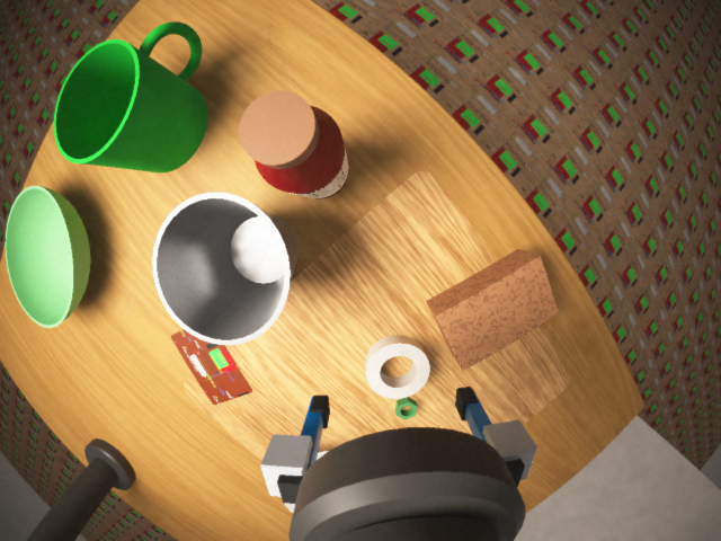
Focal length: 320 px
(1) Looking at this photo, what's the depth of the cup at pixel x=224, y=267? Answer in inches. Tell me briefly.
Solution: Somewhere near 9.7 in.
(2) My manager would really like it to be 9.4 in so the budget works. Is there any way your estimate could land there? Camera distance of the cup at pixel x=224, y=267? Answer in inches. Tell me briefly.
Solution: Roughly 9.7 in.
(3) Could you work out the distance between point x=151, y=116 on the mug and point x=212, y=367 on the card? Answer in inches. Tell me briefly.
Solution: ~9.1 in
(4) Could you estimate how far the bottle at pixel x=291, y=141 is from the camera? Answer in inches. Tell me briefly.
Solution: Maybe 4.4 in.
